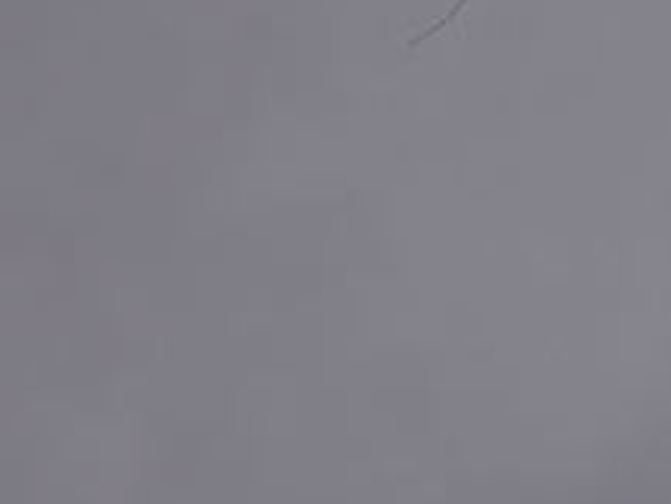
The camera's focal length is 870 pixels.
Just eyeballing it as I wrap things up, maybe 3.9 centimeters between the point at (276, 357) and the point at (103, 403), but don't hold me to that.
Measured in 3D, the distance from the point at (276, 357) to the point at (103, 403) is 3.4 centimeters.
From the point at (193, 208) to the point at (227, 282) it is 1.5 centimeters.
